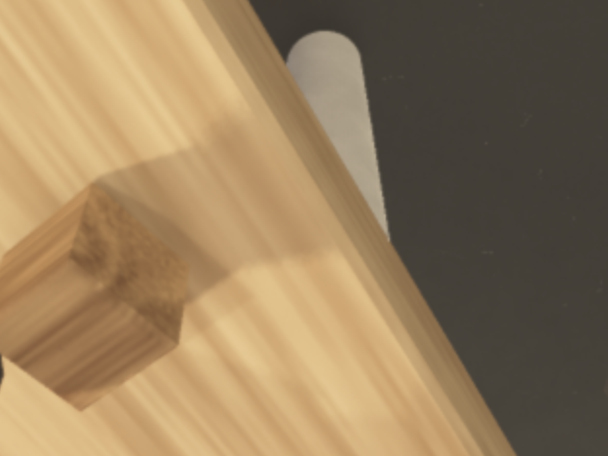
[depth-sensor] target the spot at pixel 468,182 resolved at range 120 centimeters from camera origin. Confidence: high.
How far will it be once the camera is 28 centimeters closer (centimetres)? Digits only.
92
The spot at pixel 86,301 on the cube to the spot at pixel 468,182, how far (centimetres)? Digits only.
109.9
